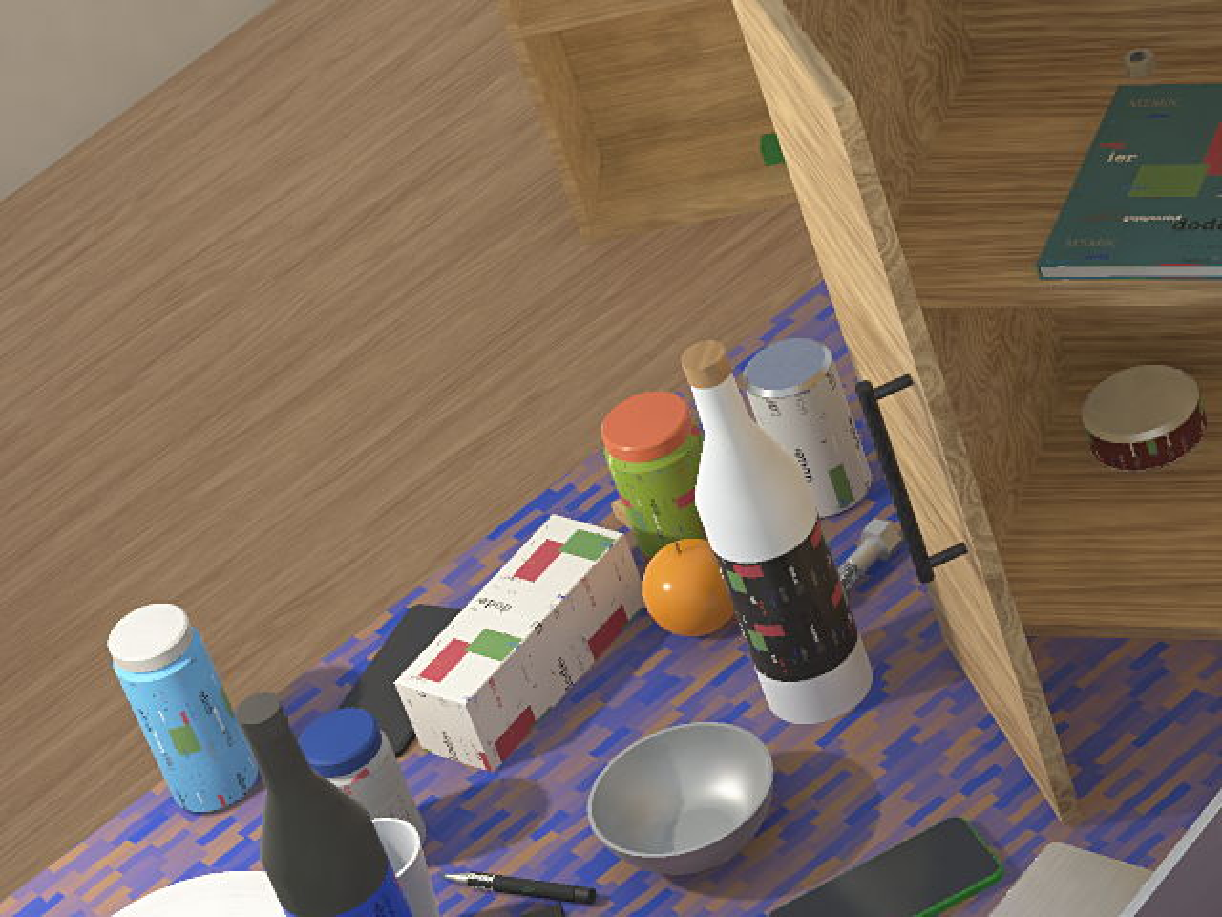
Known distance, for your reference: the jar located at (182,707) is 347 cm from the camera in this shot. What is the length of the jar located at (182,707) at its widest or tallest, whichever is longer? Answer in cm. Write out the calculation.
Depth: about 347.0 cm (as stated)
Edge pixels: (137, 609), (227, 805)
Apparent size = sqrt((227 - 137)^2 + (805 - 609)^2) = 216 px
Focal length: about 5160 px
Physical size = depth * apparent size / focal length = 347.0 * 216 / 5160 = 14.5 cm
